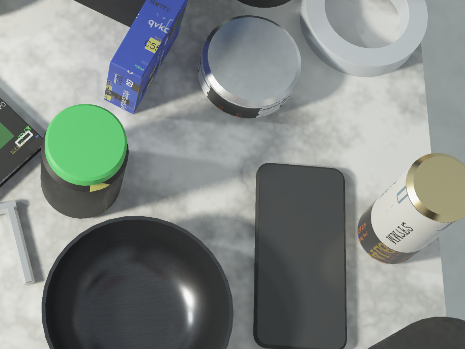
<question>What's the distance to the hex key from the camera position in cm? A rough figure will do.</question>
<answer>Around 87 cm.</answer>
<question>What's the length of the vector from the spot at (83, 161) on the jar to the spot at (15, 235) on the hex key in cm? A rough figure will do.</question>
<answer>Roughly 11 cm in a straight line.</answer>
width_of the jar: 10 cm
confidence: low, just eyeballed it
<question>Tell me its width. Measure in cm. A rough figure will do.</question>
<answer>Roughly 7 cm.</answer>
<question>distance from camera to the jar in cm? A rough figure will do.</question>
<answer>I'd estimate 80 cm.</answer>
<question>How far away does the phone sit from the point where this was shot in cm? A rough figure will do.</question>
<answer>I'd estimate 88 cm.</answer>
